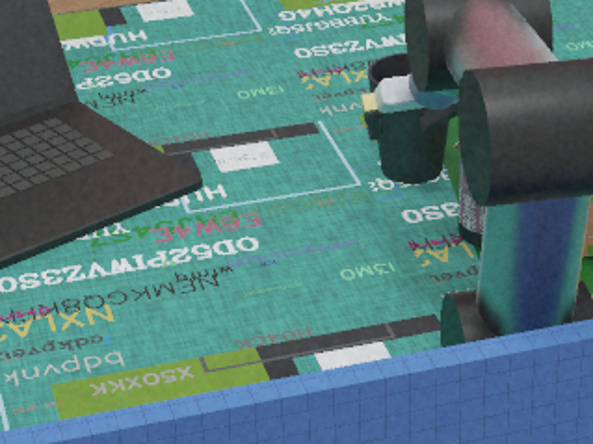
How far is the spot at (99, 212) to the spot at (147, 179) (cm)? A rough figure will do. I'd say 8 cm.
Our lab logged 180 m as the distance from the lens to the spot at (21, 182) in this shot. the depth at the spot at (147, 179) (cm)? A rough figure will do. 181 cm or so.
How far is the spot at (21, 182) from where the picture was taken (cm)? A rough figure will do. That 180 m doesn't fit this picture. I'd estimate 181 cm.
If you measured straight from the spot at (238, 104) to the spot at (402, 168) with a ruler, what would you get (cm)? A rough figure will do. Around 25 cm.
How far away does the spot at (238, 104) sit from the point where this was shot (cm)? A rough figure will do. About 197 cm from the camera.
